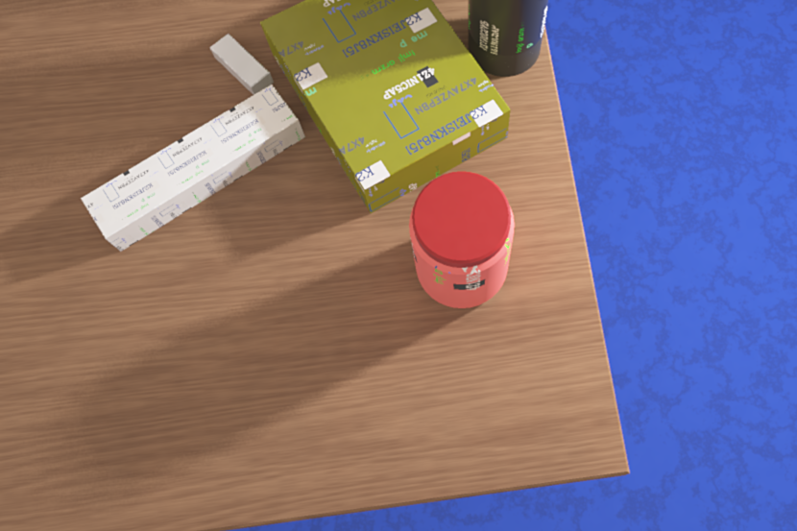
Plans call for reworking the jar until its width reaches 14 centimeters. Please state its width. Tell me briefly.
Something like 8 centimeters.
